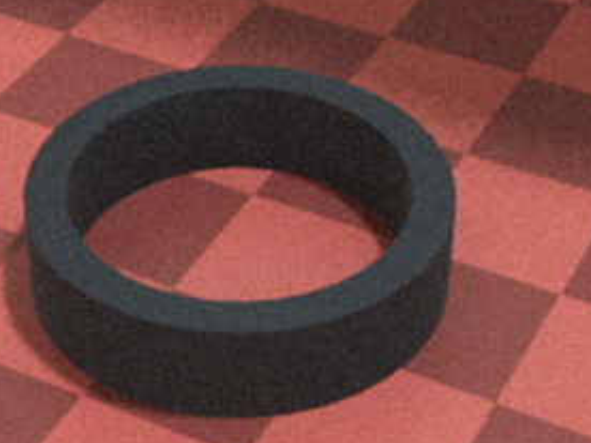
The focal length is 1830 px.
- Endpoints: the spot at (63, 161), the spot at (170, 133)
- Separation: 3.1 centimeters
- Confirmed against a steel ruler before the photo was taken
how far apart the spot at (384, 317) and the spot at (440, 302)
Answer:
2.3 centimeters.
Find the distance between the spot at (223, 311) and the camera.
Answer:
32.1 centimeters.
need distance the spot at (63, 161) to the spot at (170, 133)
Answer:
3.1 centimeters.
